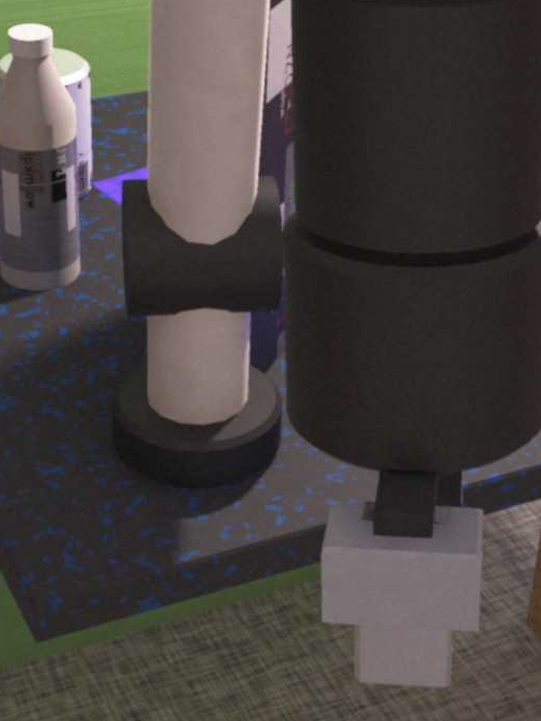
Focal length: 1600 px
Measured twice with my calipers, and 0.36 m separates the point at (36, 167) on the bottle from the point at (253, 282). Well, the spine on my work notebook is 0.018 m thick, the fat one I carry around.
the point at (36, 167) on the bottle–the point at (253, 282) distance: 0.36 m
